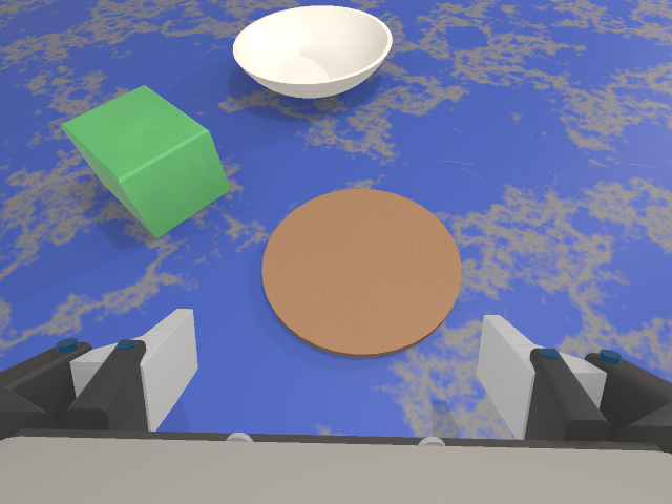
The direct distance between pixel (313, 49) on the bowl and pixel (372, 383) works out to 27.6 cm.
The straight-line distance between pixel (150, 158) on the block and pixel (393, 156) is 14 cm.
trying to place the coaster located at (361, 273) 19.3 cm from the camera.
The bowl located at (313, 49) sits 31.9 cm from the camera.
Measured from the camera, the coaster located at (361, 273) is 19 cm away.
